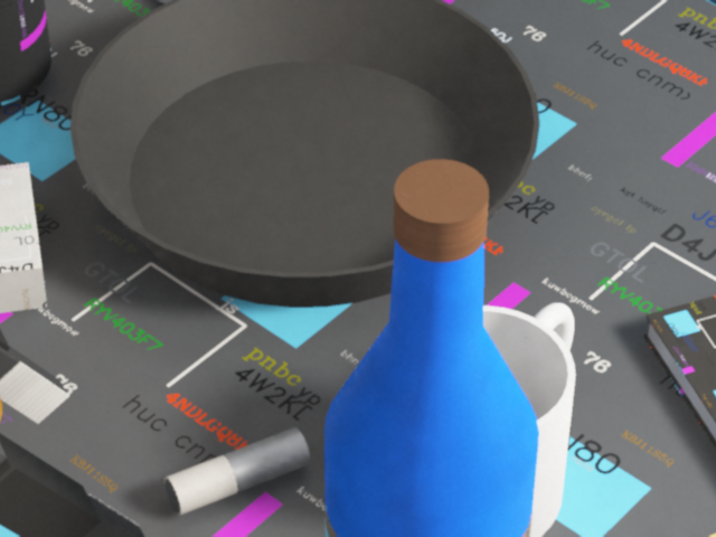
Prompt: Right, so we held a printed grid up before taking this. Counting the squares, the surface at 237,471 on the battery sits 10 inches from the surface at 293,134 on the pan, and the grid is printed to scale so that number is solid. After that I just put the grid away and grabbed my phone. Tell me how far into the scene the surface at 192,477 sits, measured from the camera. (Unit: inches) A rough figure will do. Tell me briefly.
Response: It's 39 inches away.

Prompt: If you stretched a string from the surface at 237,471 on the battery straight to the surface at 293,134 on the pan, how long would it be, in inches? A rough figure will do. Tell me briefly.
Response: You said it's 10 inches.

